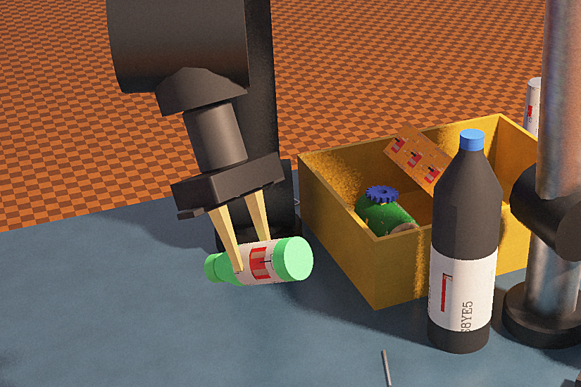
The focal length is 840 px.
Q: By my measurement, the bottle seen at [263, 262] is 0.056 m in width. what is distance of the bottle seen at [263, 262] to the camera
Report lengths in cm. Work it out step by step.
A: Real size ≈ 5.6 cm (as stated)
Edges: (255, 242), (261, 283)
Size in pixels = √((261 − 255)² + (283 − 242)²) = 41 px
Depth = focal length × real size / size in pixels = 840 × 5.6 / 41 = 114.7 cm
